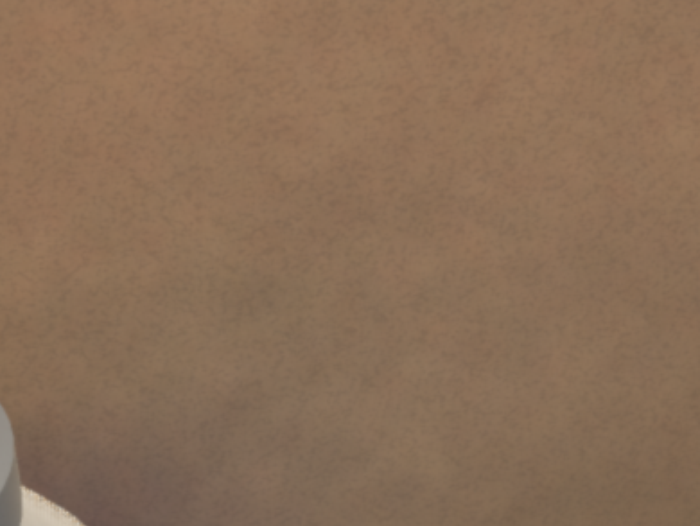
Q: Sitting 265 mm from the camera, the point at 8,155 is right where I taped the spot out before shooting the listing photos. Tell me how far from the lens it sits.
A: 265 mm
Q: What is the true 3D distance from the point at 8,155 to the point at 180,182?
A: 21 mm
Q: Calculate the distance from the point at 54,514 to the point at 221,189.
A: 42 mm
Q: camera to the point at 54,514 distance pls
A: 273 mm
